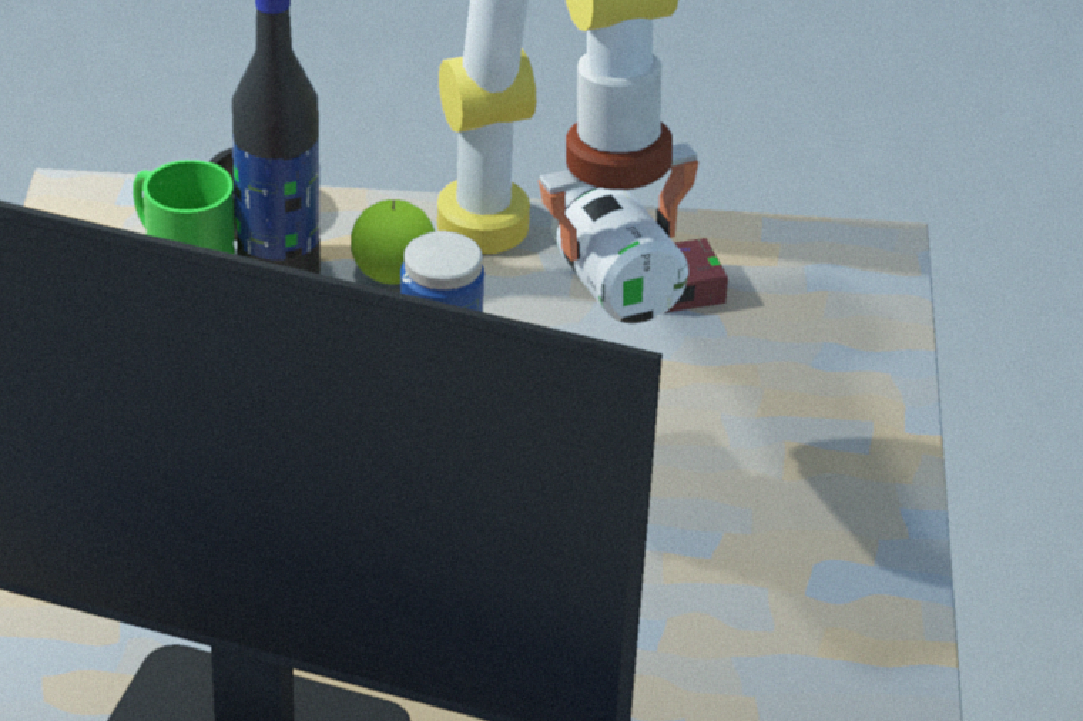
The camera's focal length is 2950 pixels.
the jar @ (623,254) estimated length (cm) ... 13
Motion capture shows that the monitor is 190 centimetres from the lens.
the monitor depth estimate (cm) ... 190
